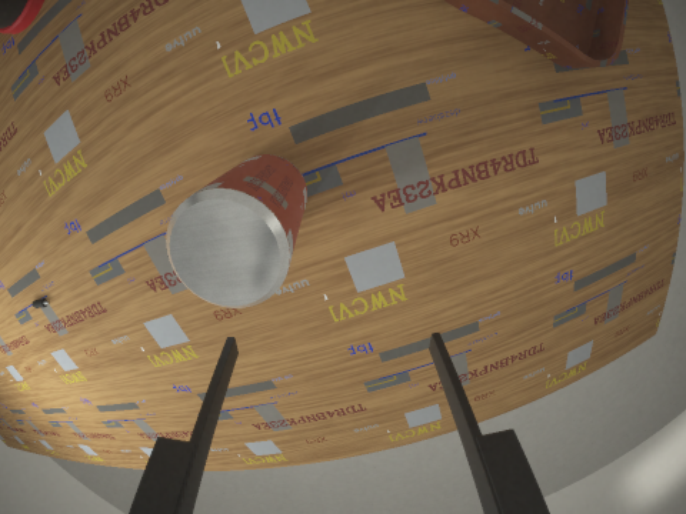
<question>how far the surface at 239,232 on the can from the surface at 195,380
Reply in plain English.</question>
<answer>Straight-line distance, the surface at 239,232 on the can to the surface at 195,380: 11.8 inches.</answer>
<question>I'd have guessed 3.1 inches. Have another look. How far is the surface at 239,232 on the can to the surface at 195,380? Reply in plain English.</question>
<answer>The segment joining the surface at 239,232 on the can and the surface at 195,380 has a length of 11.8 inches.</answer>
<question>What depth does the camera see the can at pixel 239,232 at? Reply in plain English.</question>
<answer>In camera coordinates, the can at pixel 239,232 has a depth of 5.7 inches.</answer>
